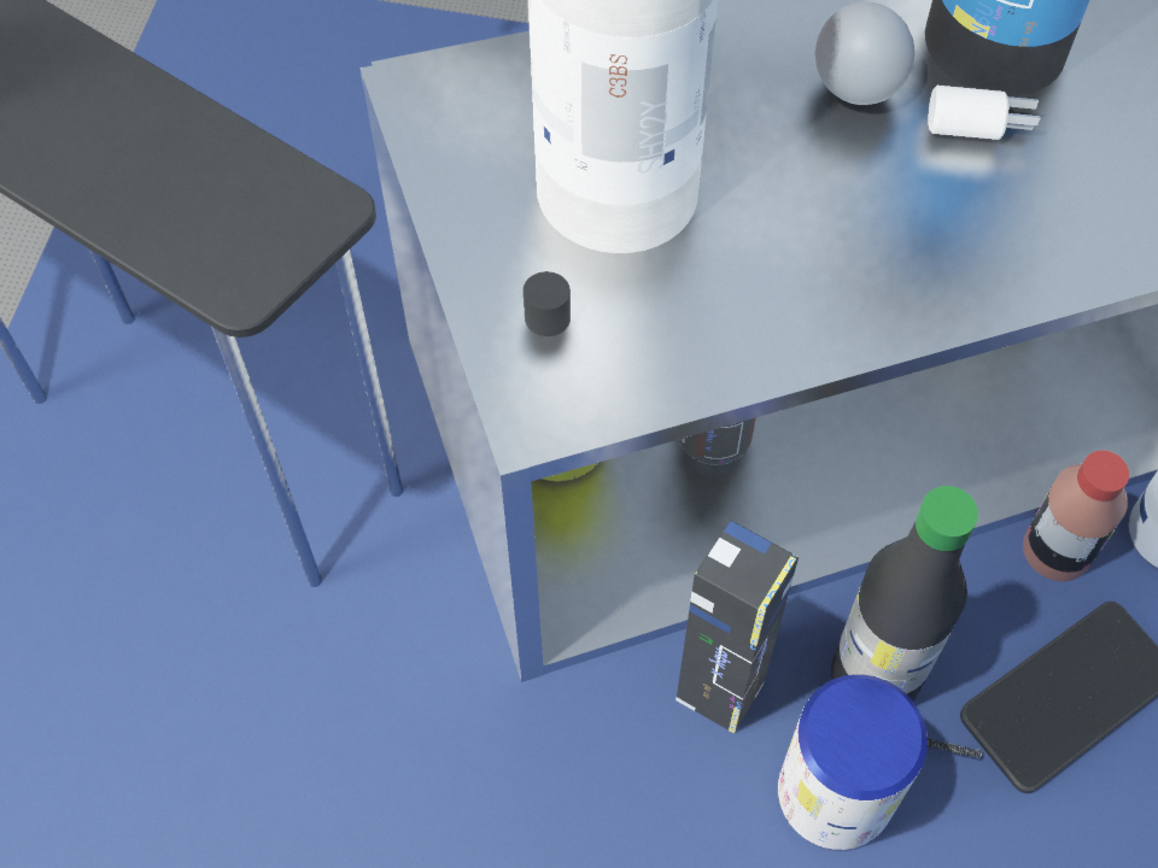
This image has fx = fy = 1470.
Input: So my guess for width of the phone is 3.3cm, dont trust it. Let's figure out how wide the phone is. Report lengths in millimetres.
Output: 69 mm
